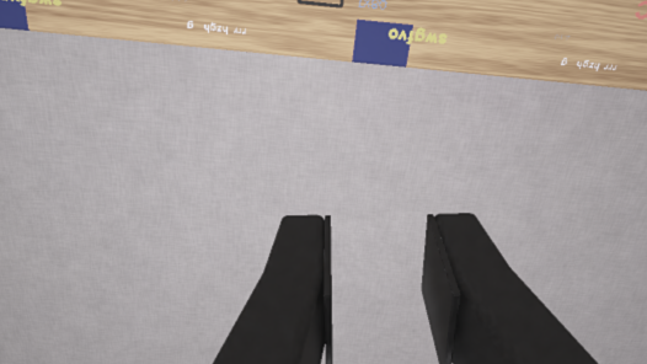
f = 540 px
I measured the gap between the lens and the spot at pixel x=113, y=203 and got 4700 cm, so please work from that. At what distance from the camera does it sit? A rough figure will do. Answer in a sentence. It looks closer to 128 cm, so I'd double-check that 4700 cm.
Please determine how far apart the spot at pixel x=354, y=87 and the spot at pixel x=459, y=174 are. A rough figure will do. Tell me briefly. Estimated: 32 cm.
